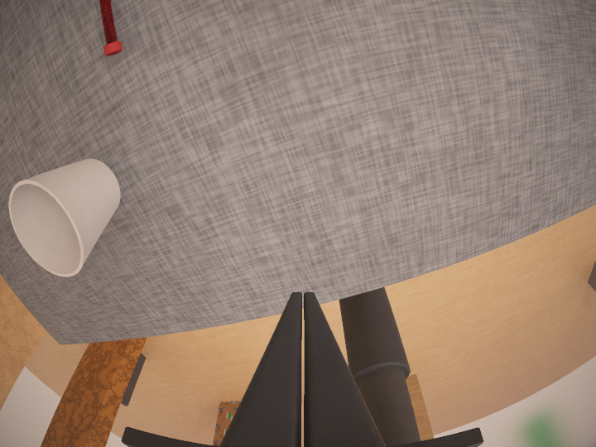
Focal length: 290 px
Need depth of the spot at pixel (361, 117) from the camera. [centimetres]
21.2 cm
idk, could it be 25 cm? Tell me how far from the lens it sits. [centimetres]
21.2 cm
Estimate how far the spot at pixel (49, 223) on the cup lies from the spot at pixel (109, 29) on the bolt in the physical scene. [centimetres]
18.1 cm
